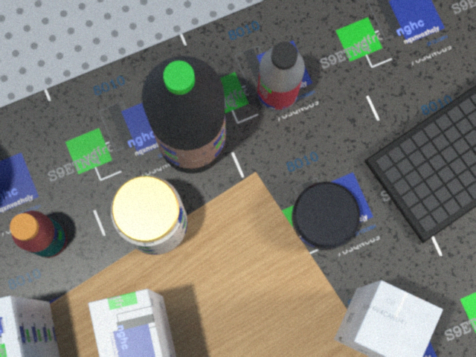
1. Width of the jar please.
7.9 cm
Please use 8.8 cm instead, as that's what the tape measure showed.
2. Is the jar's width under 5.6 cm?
No
